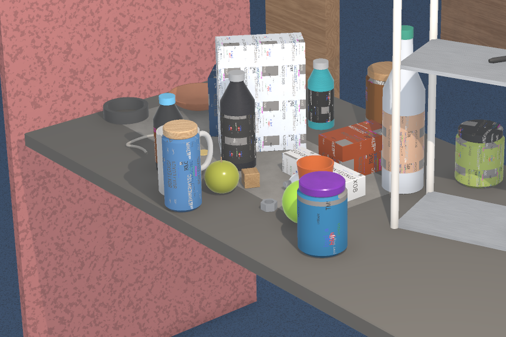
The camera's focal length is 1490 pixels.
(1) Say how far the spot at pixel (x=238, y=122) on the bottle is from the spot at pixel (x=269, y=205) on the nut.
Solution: 0.7 ft
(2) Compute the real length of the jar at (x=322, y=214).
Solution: 0.5 ft
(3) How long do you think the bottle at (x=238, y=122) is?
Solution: 0.6 ft
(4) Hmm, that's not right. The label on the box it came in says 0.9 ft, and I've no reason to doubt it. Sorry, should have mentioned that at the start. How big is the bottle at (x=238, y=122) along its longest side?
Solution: 0.9 ft
